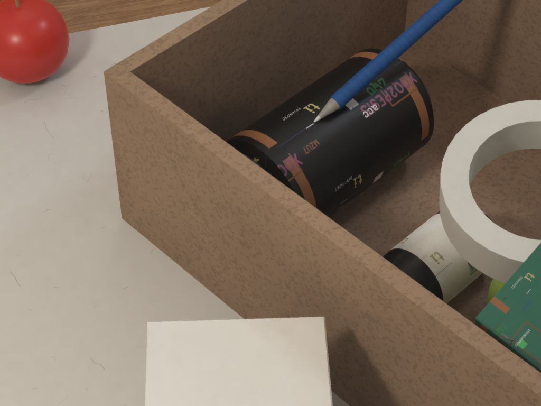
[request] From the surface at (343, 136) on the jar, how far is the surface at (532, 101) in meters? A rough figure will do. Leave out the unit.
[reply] 0.11
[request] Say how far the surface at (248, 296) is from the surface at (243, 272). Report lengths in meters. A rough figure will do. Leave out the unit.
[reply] 0.02
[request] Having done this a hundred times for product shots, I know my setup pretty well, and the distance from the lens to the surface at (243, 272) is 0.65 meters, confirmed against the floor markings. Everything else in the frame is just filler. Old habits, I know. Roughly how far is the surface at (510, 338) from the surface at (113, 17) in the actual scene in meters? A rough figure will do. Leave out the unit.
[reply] 1.54
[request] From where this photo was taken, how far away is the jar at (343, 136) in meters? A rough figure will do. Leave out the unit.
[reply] 0.68
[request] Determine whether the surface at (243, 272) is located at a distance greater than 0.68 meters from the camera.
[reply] No
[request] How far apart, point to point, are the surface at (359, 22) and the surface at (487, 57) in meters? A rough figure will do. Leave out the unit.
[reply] 0.08
